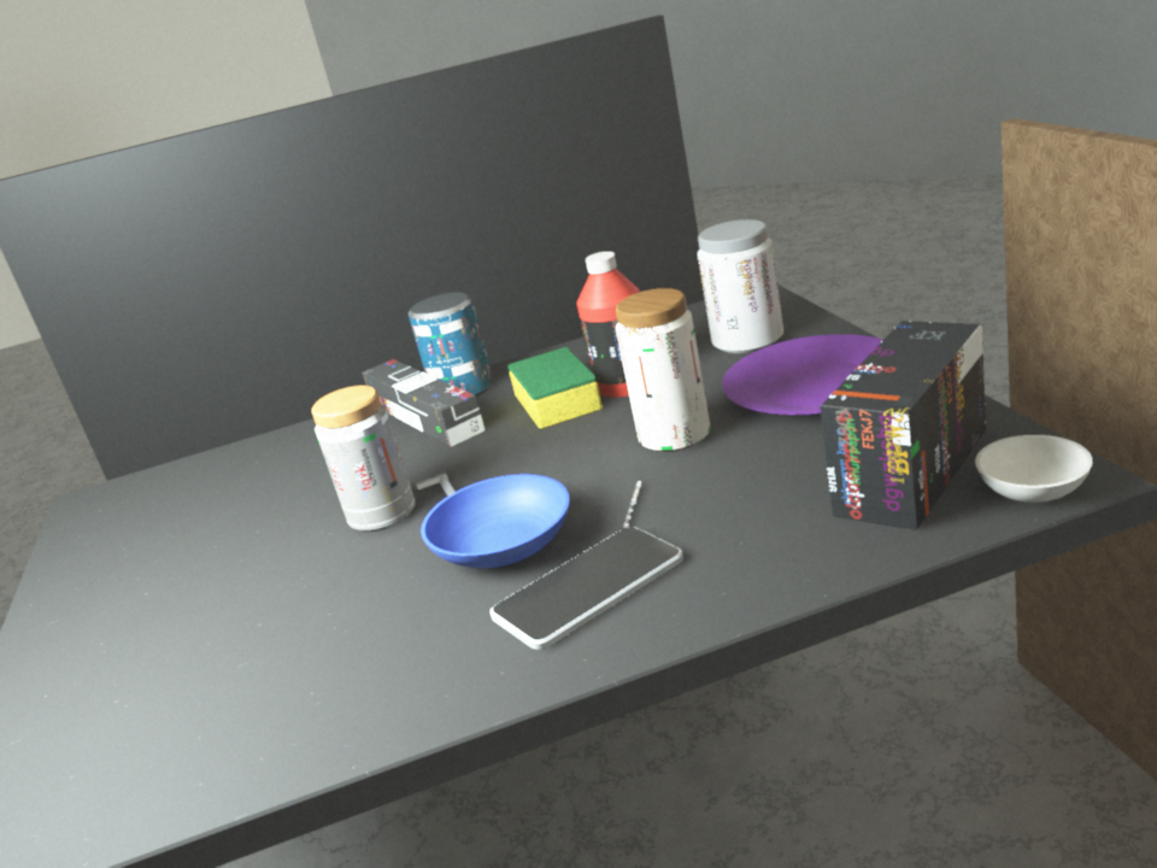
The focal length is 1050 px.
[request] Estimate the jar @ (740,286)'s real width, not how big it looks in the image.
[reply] 7.9 cm
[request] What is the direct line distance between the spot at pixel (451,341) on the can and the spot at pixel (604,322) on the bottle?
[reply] 18.9 cm
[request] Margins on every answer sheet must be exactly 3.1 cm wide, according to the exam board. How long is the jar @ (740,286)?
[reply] 14.2 cm
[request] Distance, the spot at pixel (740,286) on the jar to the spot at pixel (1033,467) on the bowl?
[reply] 39.6 cm
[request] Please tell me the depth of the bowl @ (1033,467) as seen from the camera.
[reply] 82.8 cm
